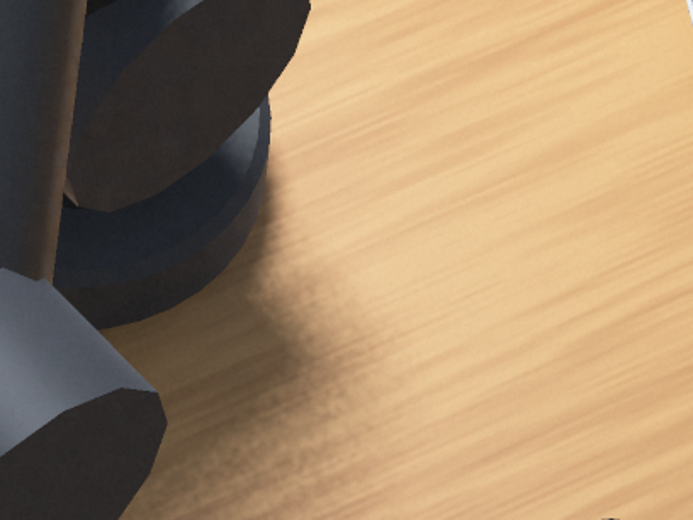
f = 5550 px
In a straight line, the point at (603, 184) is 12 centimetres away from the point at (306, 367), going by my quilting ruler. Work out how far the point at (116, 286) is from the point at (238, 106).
7 centimetres
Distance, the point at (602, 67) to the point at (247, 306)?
15 centimetres
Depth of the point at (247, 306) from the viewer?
175 centimetres
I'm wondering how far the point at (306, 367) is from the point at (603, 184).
12 centimetres
